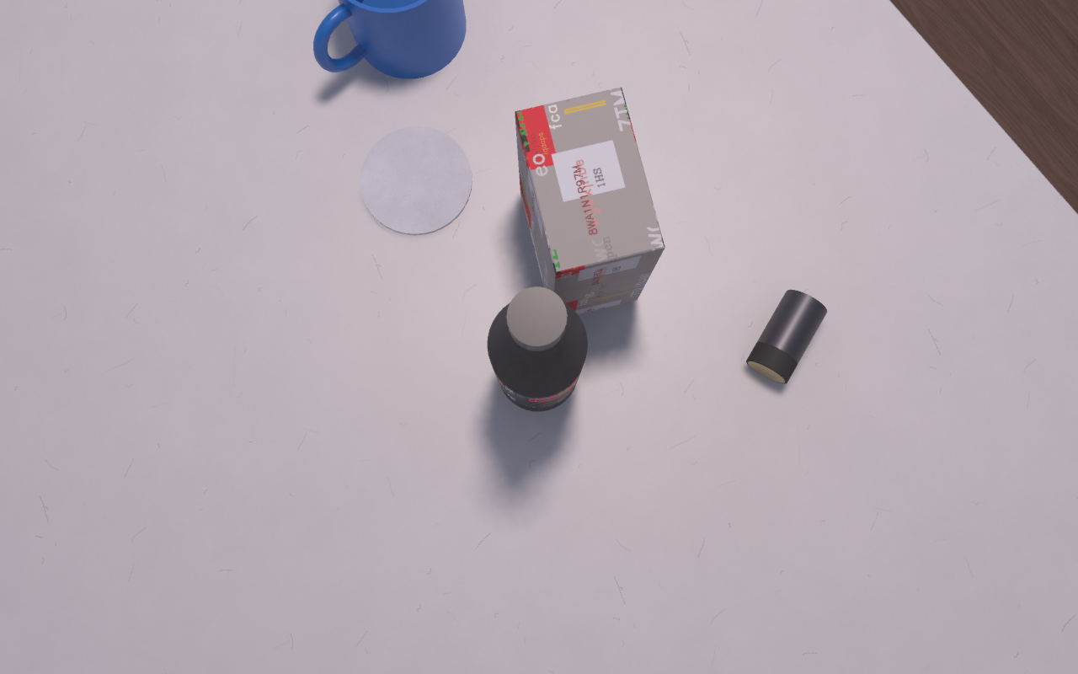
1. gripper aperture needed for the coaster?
8.5 cm
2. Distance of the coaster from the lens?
70.5 cm
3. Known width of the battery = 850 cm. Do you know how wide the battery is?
About 3.2 cm, going by the photo. Is 850 cm a typo?
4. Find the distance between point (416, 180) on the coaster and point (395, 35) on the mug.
10.8 cm
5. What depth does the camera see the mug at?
65.2 cm
